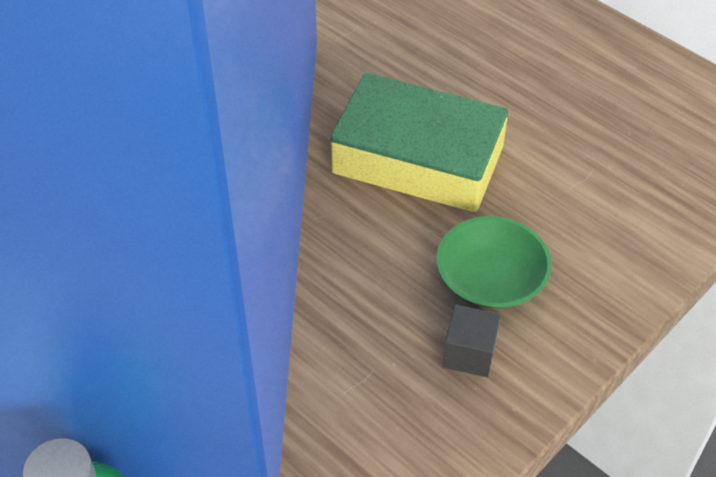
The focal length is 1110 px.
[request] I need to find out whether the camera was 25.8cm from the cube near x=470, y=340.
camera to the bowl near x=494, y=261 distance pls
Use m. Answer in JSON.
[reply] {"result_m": 0.77}
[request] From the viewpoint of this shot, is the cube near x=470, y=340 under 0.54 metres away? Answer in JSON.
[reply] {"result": false}
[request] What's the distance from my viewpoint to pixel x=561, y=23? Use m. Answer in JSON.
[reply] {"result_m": 0.934}
